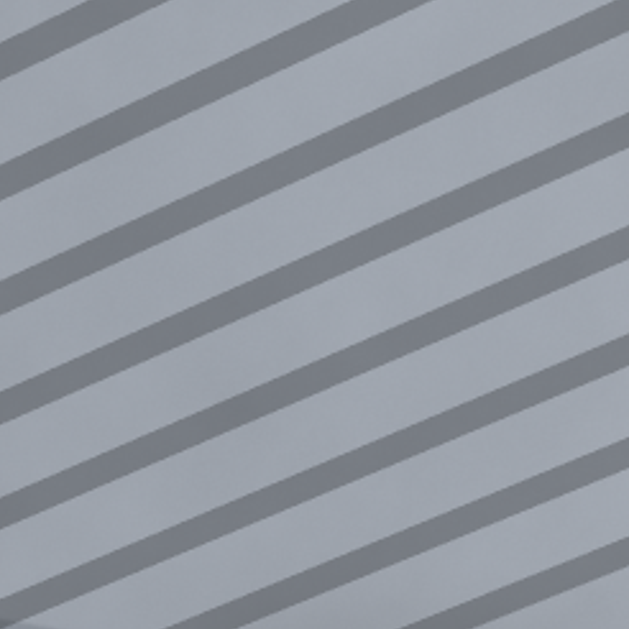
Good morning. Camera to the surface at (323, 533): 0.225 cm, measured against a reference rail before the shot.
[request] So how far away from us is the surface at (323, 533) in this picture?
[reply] About 0.225 metres, going by the photo. Is 0.225 cm a typo?
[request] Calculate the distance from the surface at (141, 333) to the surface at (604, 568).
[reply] around 0.117 metres
